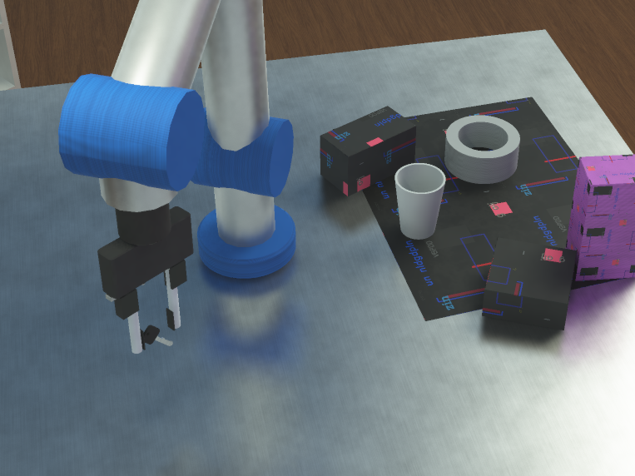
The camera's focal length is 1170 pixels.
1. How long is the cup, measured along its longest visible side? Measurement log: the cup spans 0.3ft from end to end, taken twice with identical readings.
0.3ft
